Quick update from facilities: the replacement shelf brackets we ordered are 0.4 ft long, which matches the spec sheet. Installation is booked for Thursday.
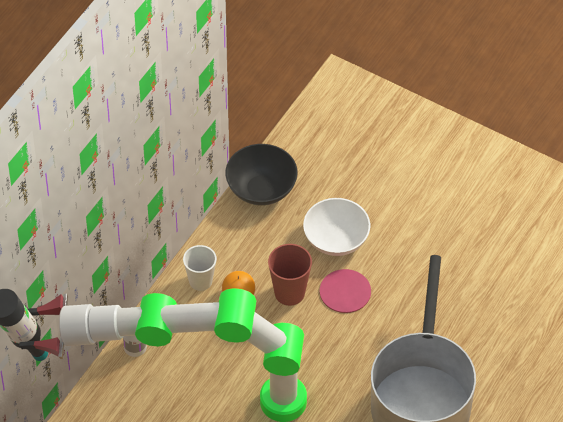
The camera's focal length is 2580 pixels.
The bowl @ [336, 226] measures 0.4 ft across.
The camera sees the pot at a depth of 16.6 ft.
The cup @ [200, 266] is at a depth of 17 ft.
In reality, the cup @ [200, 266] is 0.2 ft wide.
